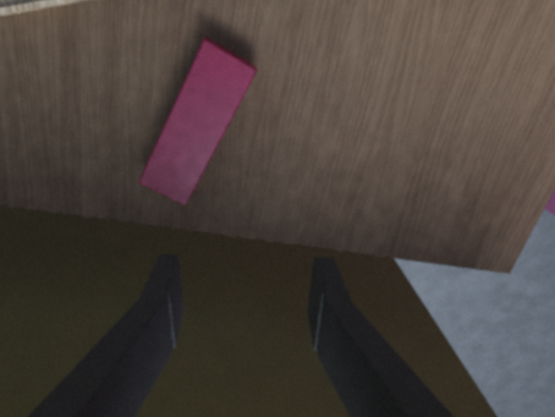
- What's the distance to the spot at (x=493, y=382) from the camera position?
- Roughly 1.668 metres from the viewpoint.
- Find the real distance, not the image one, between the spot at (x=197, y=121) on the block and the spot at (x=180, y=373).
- Around 0.265 metres, point to point.
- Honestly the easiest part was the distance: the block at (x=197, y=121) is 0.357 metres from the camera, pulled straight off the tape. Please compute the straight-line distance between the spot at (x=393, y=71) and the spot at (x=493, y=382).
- It comes to 1.671 metres.
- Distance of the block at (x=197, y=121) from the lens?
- The answer is 0.357 metres.
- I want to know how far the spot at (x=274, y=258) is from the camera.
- The camera is 0.712 metres from the spot at (x=274, y=258).
